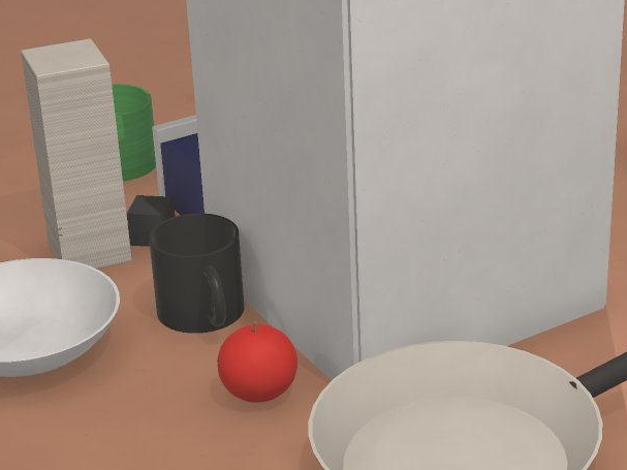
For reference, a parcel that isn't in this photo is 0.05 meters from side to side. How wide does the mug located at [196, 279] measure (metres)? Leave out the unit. 0.08
